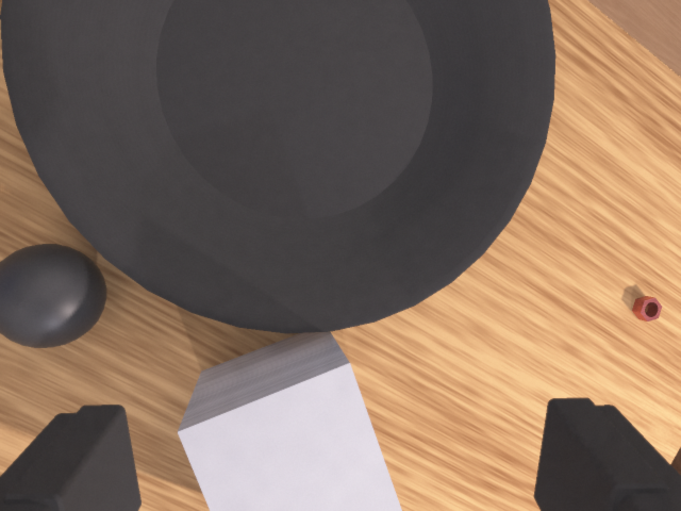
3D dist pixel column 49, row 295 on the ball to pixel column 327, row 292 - 85 mm.
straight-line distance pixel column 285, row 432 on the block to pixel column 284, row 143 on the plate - 100 mm.
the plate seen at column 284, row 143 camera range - 168 mm.
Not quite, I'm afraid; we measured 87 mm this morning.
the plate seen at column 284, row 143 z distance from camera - 87 mm.
